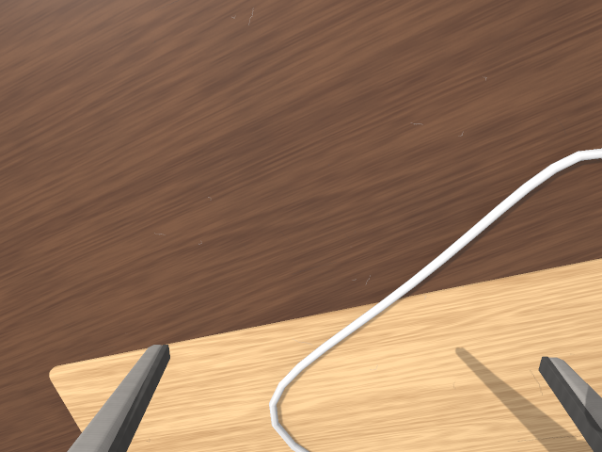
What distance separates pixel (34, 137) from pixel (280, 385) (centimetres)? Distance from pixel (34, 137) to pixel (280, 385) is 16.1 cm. 16.1
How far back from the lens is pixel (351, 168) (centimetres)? 18.3
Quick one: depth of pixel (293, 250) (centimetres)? 19.8
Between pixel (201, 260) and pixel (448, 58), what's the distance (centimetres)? 13.4
